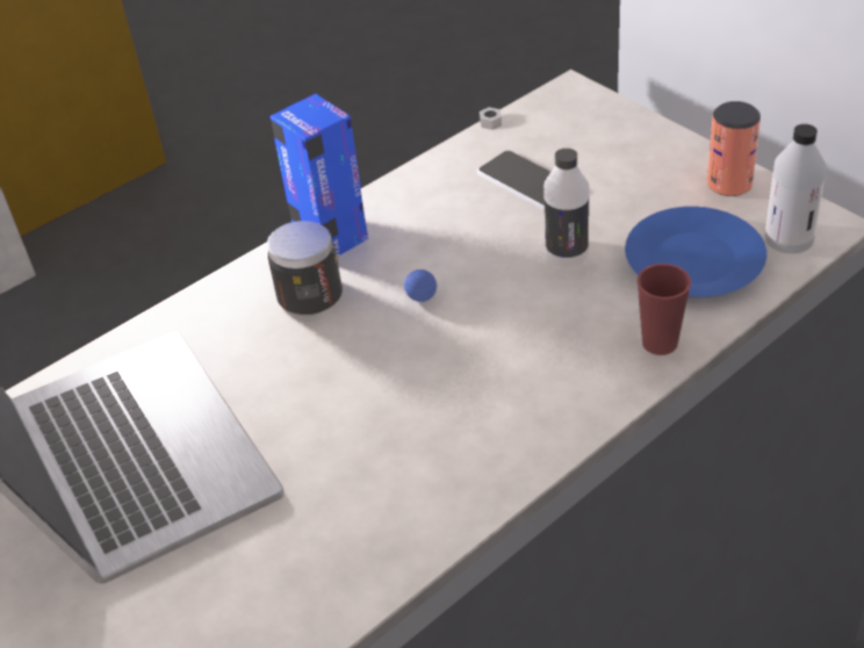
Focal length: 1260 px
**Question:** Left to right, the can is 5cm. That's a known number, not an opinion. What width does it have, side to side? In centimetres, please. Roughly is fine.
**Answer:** 5cm.

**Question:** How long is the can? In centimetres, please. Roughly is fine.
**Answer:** 10cm.

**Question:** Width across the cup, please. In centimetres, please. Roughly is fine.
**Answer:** 4cm.

